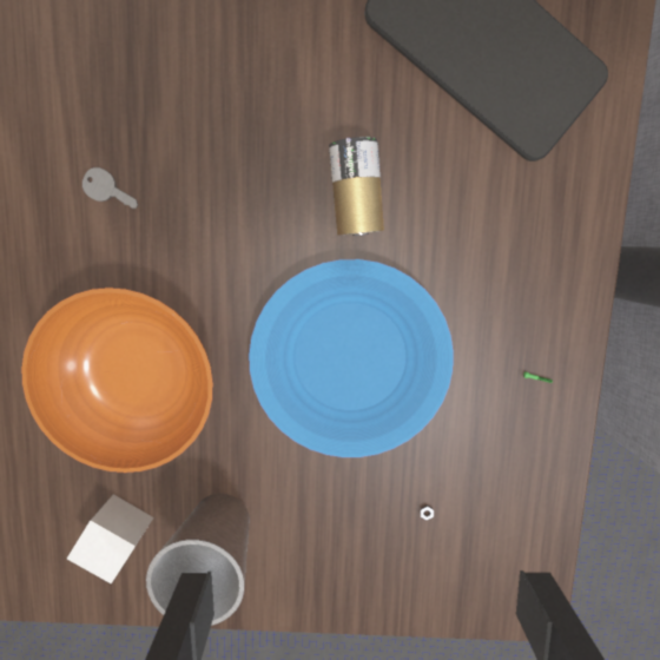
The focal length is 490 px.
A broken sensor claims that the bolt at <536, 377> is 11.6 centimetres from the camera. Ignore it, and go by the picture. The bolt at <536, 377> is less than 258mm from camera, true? No.
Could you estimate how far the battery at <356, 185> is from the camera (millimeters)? 320mm.
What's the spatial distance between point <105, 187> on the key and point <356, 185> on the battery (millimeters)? 182mm.
